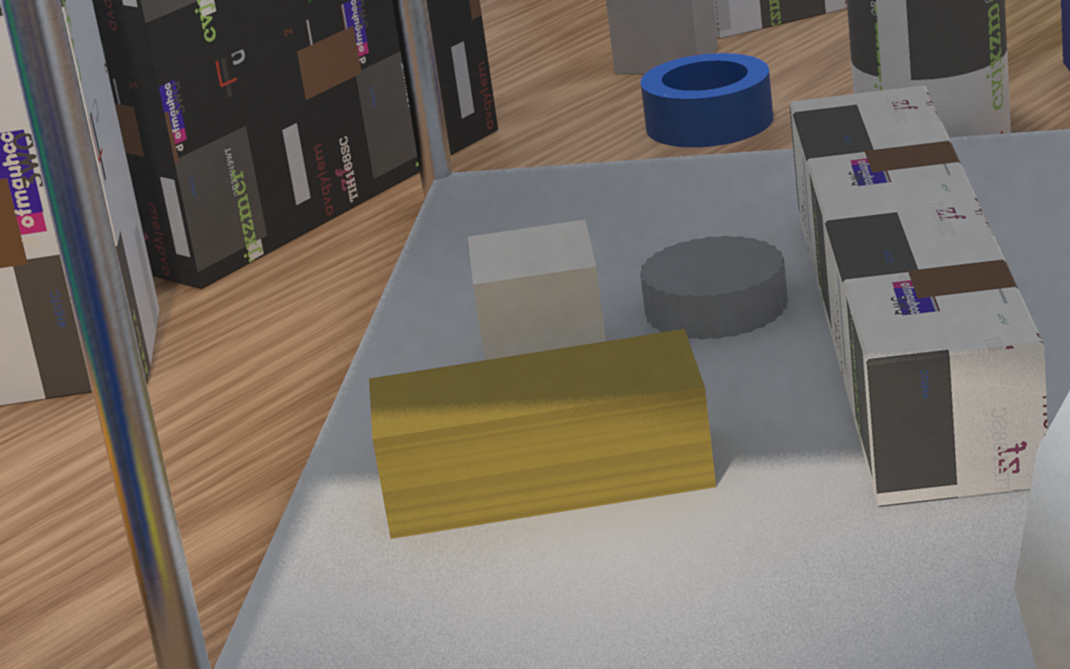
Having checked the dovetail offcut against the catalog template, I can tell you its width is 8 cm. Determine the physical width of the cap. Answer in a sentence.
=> For the cap, the width is 4.1 cm.
